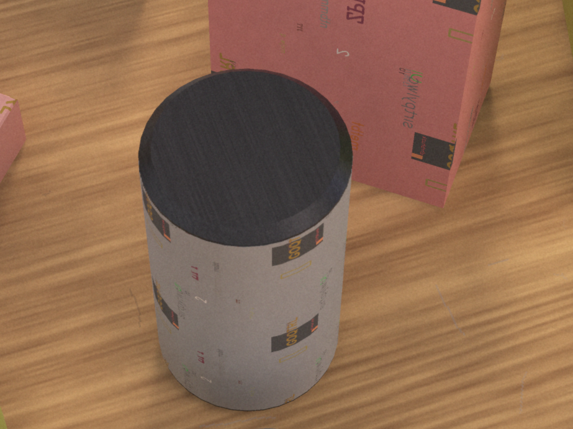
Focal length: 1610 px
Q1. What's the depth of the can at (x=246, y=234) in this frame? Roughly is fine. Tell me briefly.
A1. The can at (x=246, y=234) is at a depth of 47 cm.

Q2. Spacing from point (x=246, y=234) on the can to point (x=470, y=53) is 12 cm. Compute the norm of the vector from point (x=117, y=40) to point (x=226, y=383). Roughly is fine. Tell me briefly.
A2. Point (x=117, y=40) and point (x=226, y=383) are 18 cm apart.

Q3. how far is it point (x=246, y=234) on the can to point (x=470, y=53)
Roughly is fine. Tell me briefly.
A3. Measured in 3D, the distance from point (x=246, y=234) on the can to point (x=470, y=53) is 12 cm.

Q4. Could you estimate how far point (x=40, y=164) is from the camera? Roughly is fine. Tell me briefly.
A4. The camera sees point (x=40, y=164) at a depth of 65 cm.

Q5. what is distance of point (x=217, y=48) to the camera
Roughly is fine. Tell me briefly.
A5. Point (x=217, y=48) sits 60 cm from the camera.

